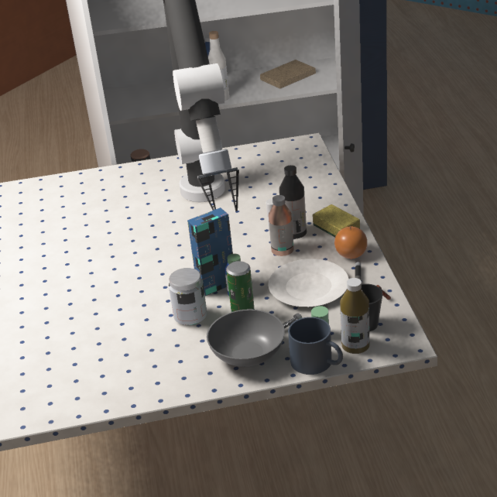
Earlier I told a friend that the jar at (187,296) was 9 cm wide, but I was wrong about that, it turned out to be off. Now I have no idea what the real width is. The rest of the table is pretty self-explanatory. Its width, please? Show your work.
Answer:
Depth: about 226.5 cm
Endpoints: (170, 298), (204, 294)
Size in the image = sqrt((204 - 170)^2 + (298 - 294)^2) = 34 px
Focal length: about 1020 px
Real size = depth * size in the image / focal length = 226.5 * 34 / 1020 = 7.5 cm
